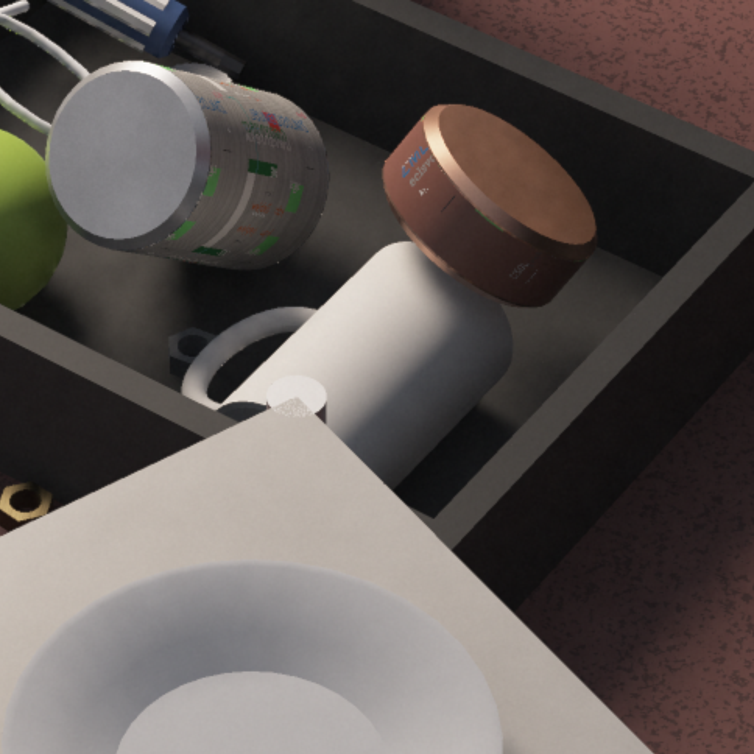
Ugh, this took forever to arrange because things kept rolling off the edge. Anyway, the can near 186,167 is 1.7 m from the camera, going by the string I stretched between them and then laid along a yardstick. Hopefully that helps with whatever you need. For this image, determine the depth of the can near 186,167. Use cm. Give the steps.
Distance from the camera = 170.0 cm (as stated)
So the depth is 170.0 cm.
